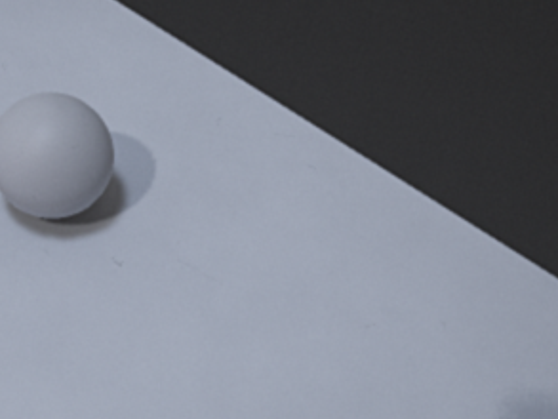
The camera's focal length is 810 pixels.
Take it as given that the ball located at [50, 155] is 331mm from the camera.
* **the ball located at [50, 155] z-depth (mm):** 331
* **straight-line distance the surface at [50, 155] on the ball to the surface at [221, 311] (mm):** 101
